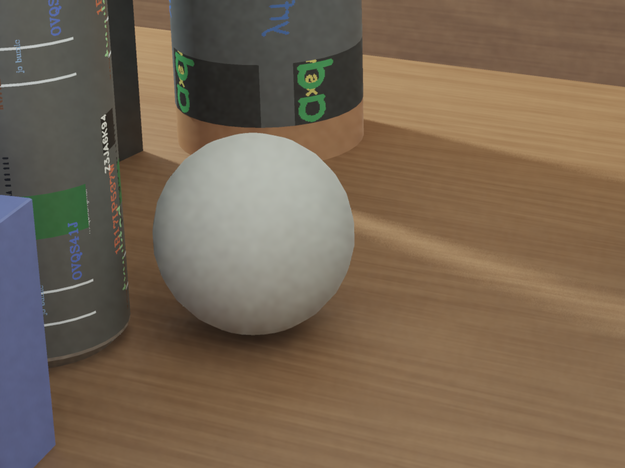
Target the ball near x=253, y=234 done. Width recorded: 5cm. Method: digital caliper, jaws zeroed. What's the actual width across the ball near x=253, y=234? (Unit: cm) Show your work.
True size ≈ 5.0 cm, as given
Answer: 5.0 cm
